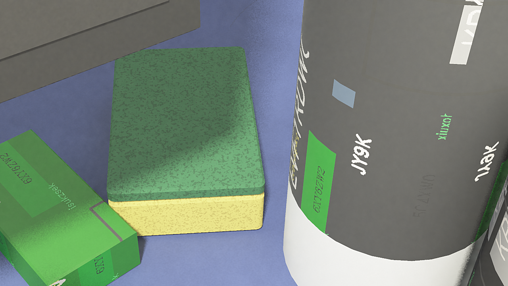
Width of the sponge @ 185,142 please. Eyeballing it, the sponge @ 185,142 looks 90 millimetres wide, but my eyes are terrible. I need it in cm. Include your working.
Depth ≈ 30.4 cm
Opposite edges: (109, 144), (257, 136)
Size in the image = √((257 - 109)² + (144 - 136)²) = 148 px
Focal length ≈ 740 px
Physical size = depth × size in the image / focal length = 30.4 × 148 / 740 = 6.1 cm
